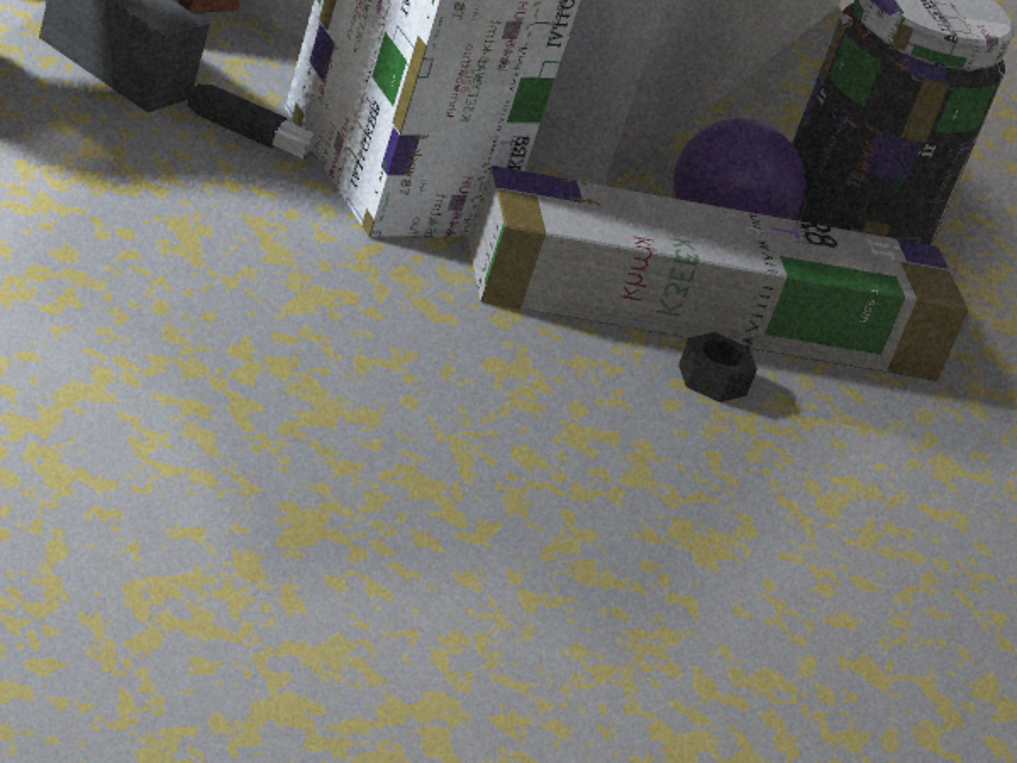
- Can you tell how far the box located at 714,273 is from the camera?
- ~41.4 inches
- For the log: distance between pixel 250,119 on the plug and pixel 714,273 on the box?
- ~8.2 inches
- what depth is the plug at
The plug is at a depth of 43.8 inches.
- 43.8 inches
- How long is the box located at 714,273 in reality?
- ~8 inches
